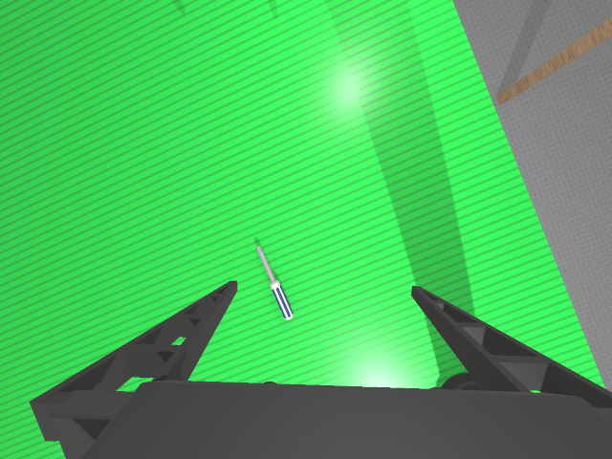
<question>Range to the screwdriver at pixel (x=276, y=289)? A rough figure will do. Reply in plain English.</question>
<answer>About 32 centimetres.</answer>
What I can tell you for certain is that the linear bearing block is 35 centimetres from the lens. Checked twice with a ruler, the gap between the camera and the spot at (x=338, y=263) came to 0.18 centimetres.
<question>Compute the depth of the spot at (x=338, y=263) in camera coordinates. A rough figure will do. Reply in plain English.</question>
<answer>0.18 centimetres can't be right. It looks like about 33 centimetres.</answer>
